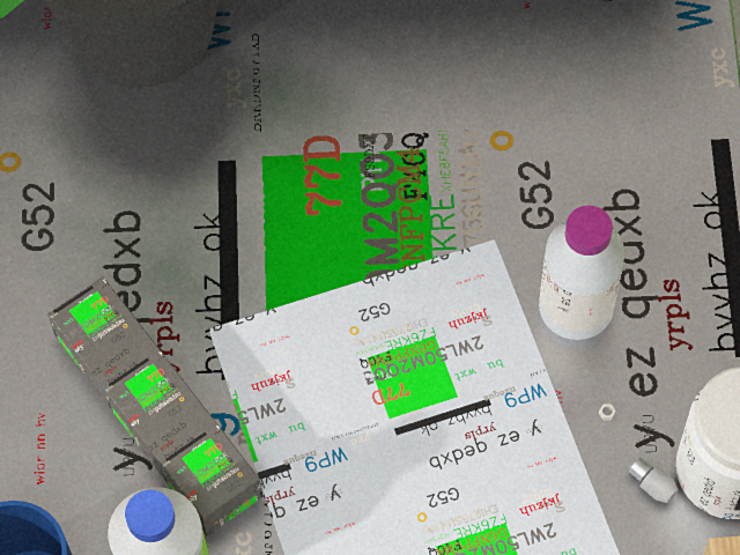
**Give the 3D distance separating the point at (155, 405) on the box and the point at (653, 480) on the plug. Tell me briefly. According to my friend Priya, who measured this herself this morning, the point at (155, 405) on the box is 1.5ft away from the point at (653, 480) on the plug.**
1.5ft

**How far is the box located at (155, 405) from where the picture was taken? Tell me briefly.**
7.1ft.

